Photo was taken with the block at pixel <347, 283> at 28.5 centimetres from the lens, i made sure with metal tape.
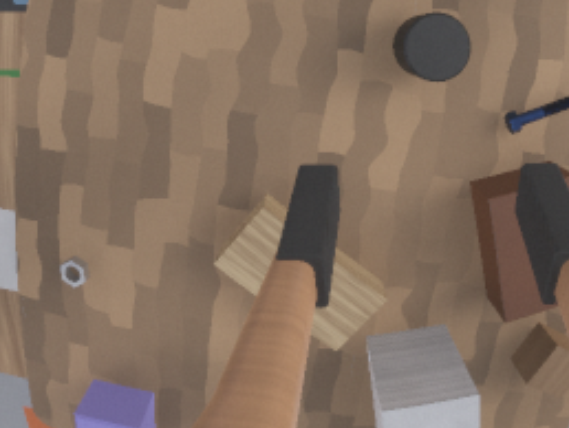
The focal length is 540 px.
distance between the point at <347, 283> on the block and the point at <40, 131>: 19.1 centimetres
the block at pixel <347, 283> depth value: 28.5 centimetres
